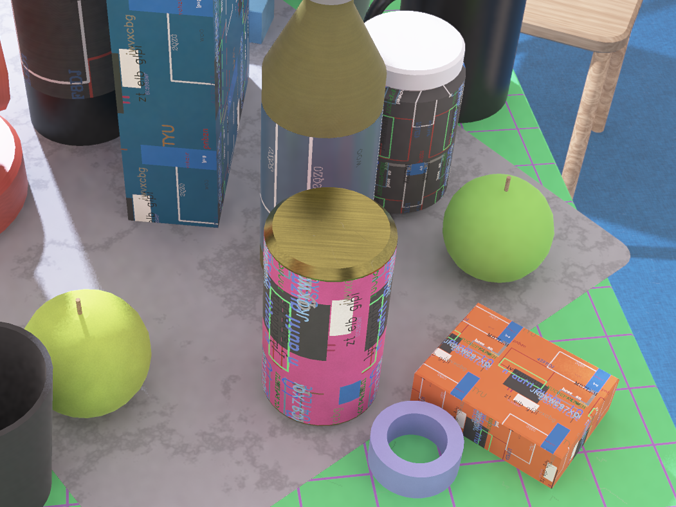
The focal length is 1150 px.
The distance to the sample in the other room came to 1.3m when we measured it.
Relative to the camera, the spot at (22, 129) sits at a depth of 0.792m.
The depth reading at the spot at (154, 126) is 0.676m.
